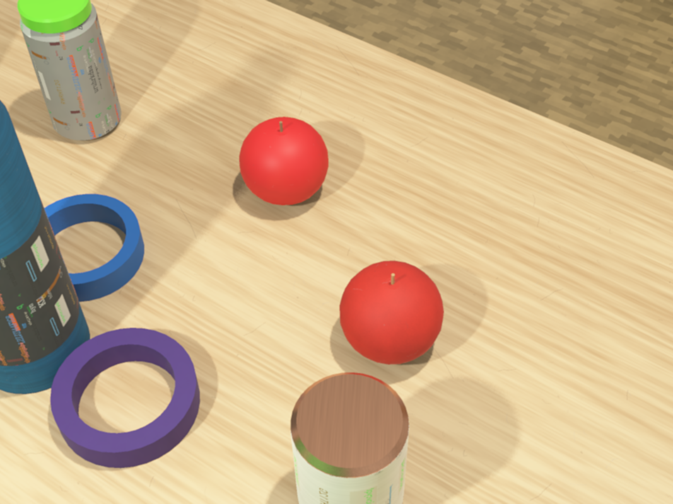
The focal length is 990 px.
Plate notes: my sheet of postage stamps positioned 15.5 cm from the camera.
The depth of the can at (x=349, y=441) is 60.1 cm.
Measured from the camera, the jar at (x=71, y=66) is 85.4 cm away.
